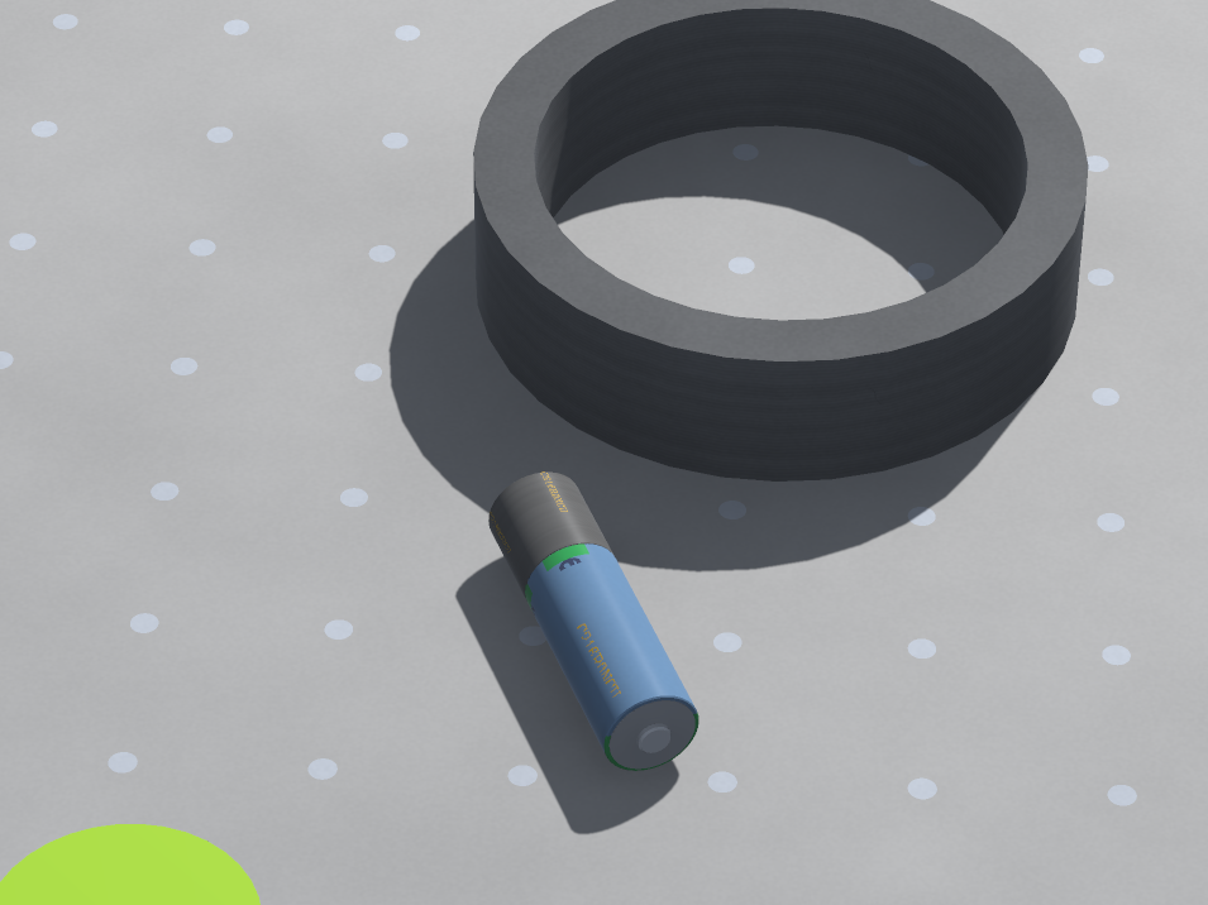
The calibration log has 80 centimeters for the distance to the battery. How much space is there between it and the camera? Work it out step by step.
Distance from the camera ~ 80.0 cm, as given
There's nothing to calculate: the depth is 80.0 cm.
